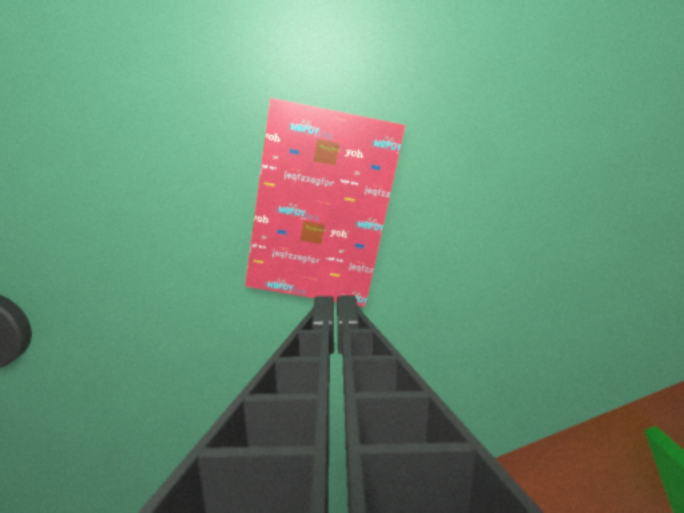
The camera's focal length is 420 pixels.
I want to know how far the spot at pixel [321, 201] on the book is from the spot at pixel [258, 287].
approx. 4.7 inches

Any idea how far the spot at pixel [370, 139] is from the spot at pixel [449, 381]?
approx. 12.1 inches

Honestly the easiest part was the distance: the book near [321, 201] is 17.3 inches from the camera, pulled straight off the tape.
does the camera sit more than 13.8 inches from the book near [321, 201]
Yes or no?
yes

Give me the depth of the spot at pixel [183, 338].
approx. 19.6 inches

